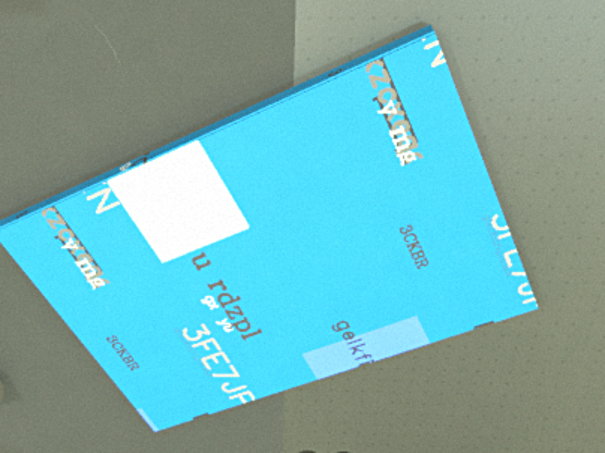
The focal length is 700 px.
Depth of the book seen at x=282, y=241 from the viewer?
It's about 347 mm away.
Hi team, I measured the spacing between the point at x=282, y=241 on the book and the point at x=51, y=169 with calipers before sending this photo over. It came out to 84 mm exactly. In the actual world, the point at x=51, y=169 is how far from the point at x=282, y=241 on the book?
84 mm
